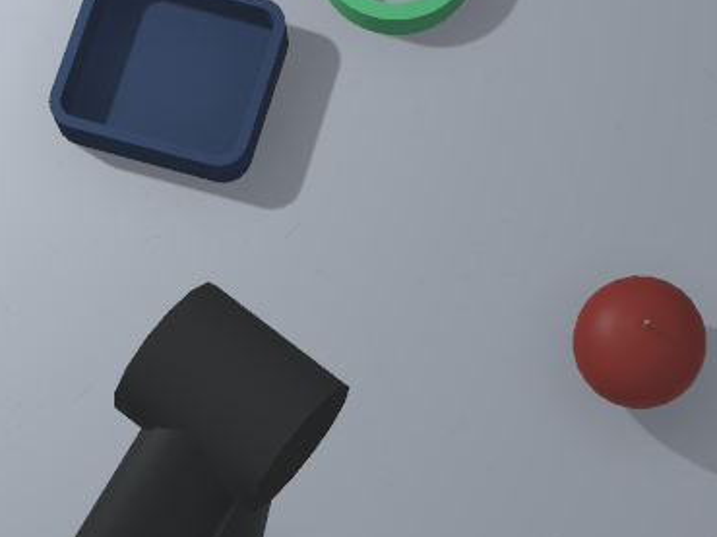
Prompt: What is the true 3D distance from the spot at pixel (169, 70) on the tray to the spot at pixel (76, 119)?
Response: Around 0.2ft

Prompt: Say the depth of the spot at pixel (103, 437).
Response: Around 4.3ft

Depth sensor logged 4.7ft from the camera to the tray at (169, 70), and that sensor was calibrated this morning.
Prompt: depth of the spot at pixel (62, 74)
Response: Around 4.6ft

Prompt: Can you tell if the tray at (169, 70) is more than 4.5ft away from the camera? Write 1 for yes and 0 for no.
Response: 1

